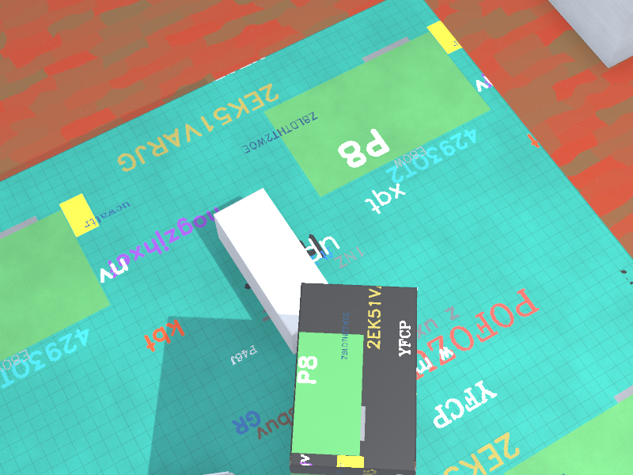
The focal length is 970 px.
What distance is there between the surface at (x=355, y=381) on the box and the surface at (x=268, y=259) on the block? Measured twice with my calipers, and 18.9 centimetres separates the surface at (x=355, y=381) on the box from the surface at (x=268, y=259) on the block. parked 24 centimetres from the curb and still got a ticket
Using the given value, 18.9 centimetres.

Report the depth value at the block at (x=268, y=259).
That's 65.3 centimetres.

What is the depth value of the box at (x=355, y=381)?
48.1 centimetres.

